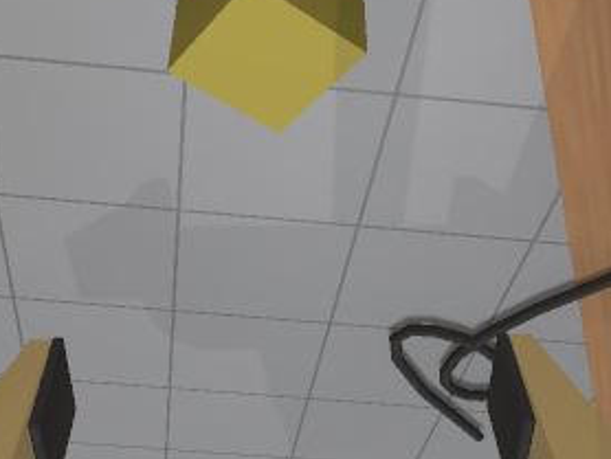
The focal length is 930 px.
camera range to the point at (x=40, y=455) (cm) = 13.5
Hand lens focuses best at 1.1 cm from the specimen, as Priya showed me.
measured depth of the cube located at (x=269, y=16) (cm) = 19.3
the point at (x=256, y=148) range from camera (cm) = 26.9
